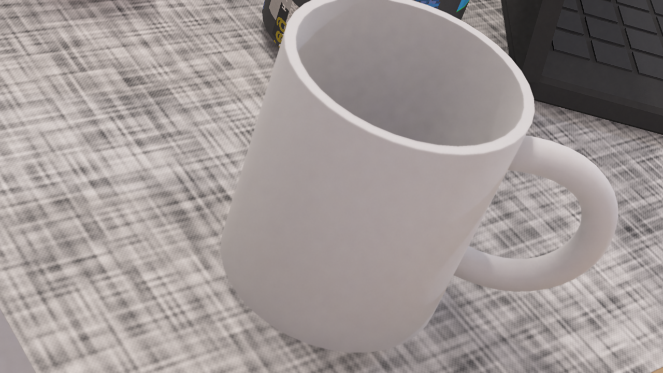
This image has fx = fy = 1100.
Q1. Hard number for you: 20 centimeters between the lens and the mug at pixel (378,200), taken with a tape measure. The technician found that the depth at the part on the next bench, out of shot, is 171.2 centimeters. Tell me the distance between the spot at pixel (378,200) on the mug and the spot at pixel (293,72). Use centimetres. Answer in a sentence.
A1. Between the spot at pixel (378,200) on the mug and the spot at pixel (293,72), the distance is 2.8 centimeters.

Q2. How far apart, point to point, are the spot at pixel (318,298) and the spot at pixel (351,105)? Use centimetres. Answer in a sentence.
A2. A string stretched from the spot at pixel (318,298) to the spot at pixel (351,105) would measure 4.9 centimeters.

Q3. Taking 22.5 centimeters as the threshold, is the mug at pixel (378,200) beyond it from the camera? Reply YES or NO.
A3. NO

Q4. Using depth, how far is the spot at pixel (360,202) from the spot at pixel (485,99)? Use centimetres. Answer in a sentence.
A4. Between the spot at pixel (360,202) and the spot at pixel (485,99), the distance is 4.4 centimeters.

